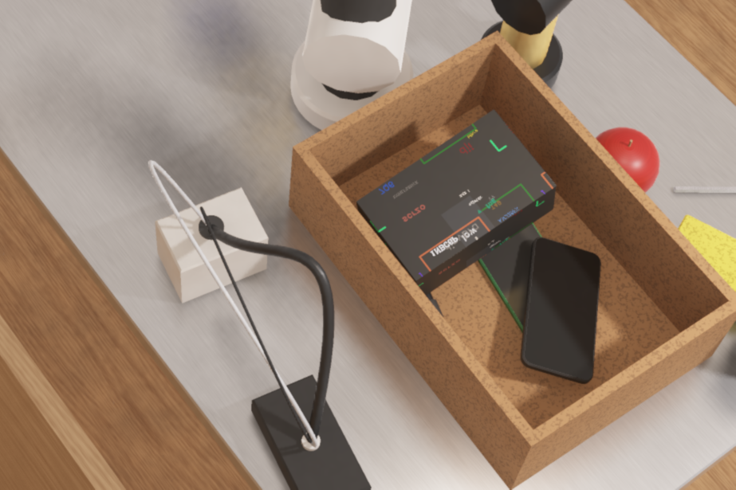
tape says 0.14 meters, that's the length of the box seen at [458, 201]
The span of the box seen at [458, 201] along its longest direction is 0.14 meters.
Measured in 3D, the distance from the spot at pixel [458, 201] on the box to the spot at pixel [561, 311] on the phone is 0.13 meters.
